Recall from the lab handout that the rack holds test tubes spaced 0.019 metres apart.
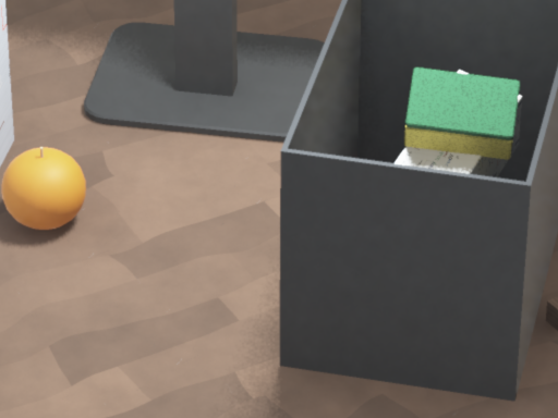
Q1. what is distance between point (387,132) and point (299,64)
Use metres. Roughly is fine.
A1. 0.2

